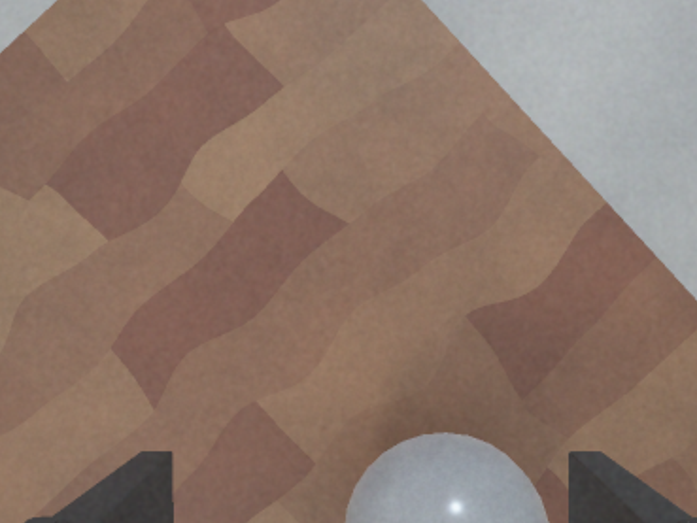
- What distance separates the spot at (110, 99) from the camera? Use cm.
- 24.3cm
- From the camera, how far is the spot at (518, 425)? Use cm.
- 23.6cm
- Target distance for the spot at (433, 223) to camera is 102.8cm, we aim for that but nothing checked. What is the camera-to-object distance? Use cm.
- 23.9cm
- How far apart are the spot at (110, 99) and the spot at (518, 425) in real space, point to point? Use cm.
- 18.1cm
